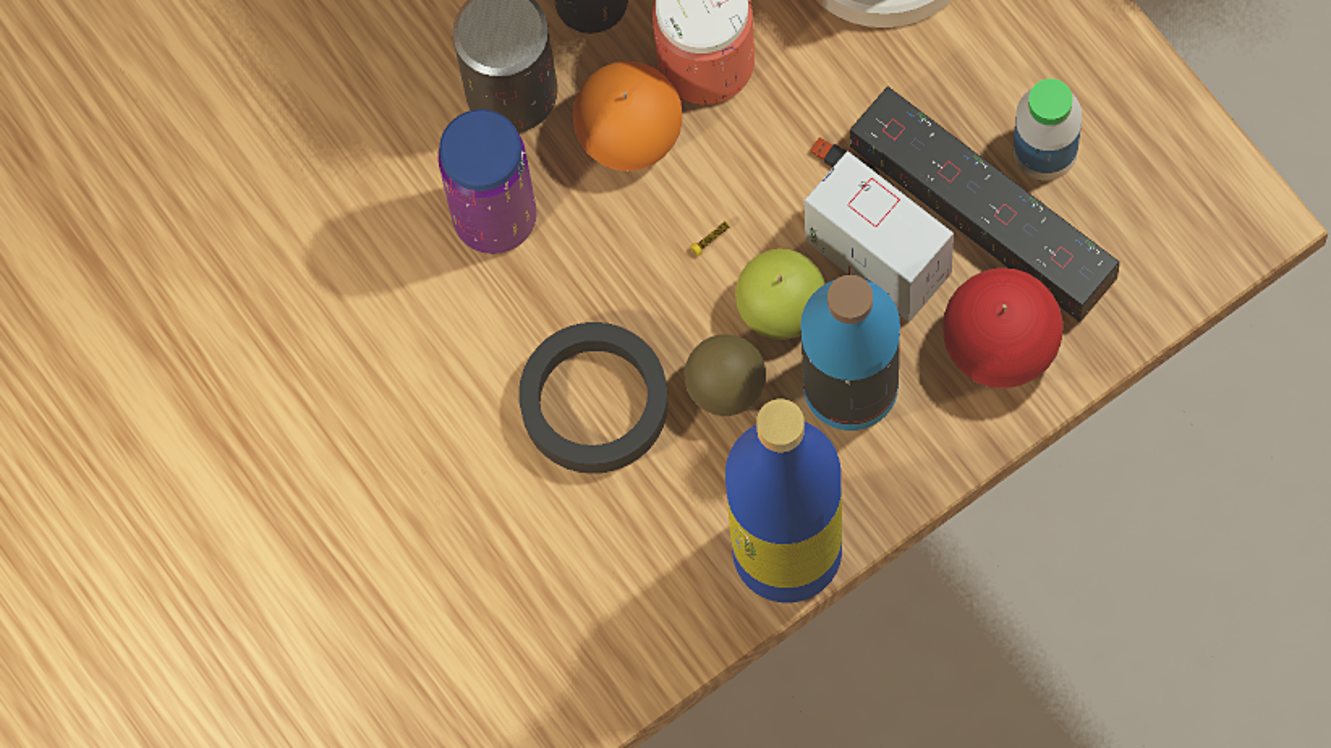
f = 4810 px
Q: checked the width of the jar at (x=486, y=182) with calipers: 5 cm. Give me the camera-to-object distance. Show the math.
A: True size ~ 5.0 cm (as stated)
Edge pixels: (445, 189), (527, 173)
Size in the image = sqrt((527 - 445)**2 + (189 - 173)**2) = 84 px
Distance from the camera = focal length * true size / size in the image = 4810 * 5.0 / 84 = 286.3 cm
